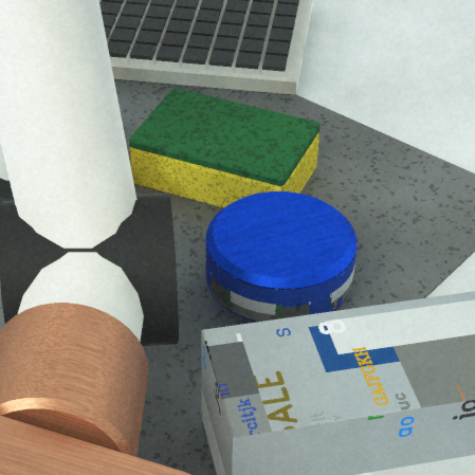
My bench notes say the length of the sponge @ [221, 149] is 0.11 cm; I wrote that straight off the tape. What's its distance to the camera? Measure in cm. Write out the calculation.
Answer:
0.11 cm can't be right, so I'll go by the picture.
True size ≈ 11.2 cm
Endpoints: (135, 132), (310, 174)
Apparent size = √((310 - 135)² + (174 - 132)²) = 180 px
Focal length ≈ 1130 px
Depth = focal length × true size / apparent size = 1130 × 11.2 / 180 = 70.3 cm
